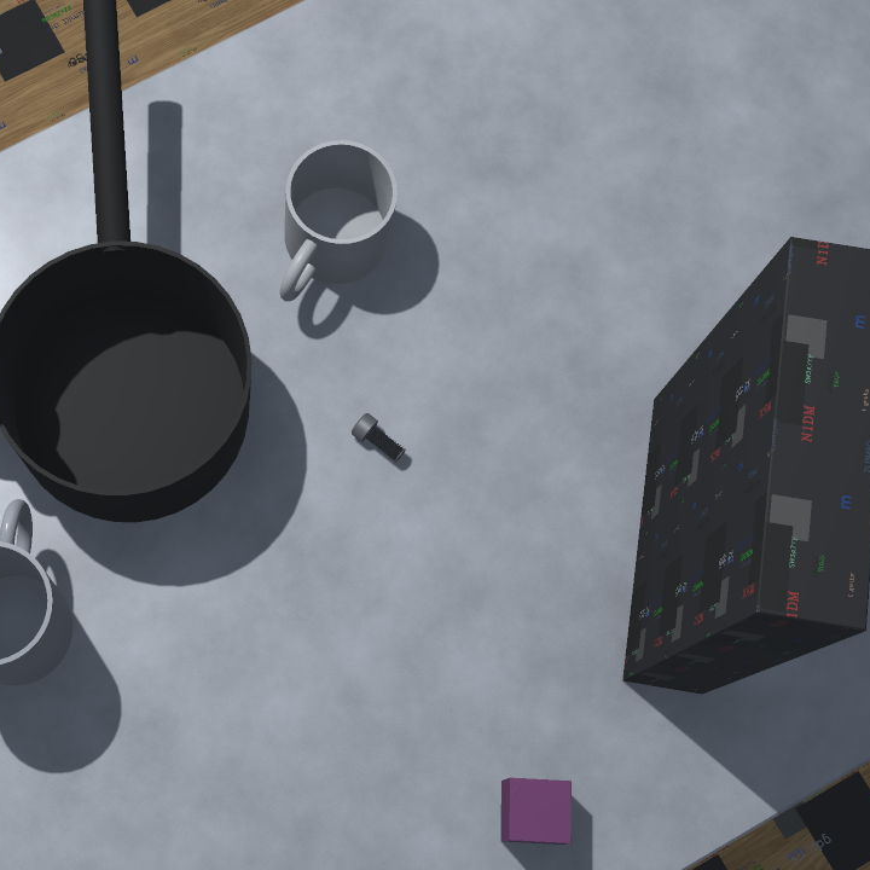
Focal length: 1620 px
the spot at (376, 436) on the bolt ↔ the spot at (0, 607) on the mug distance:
0.28 metres
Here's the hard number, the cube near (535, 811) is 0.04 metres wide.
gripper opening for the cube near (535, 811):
0.04 metres
